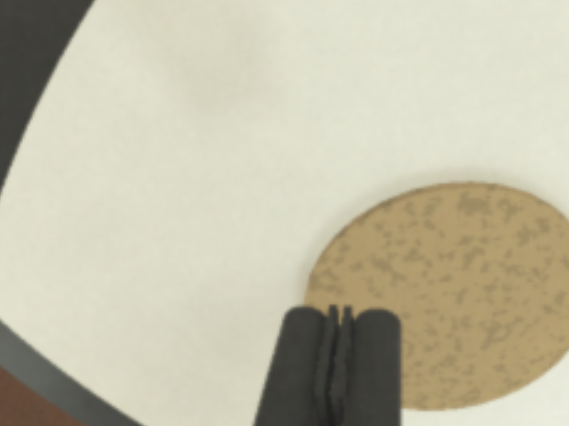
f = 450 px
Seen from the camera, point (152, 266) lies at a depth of 5.8 in.
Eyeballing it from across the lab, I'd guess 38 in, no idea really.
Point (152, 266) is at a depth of 5.8 in.
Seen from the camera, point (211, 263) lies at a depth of 5.6 in.
